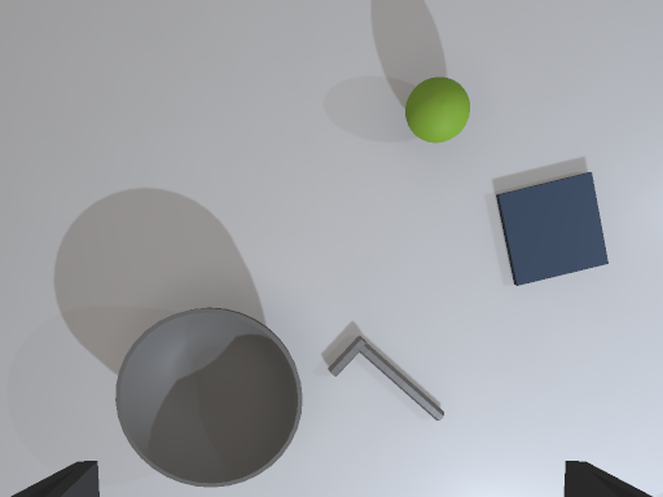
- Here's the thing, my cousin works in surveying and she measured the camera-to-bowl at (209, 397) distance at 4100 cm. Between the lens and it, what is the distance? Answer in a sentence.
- That 4100 cm doesn't fit this picture. I'd estimate 35.8 cm.
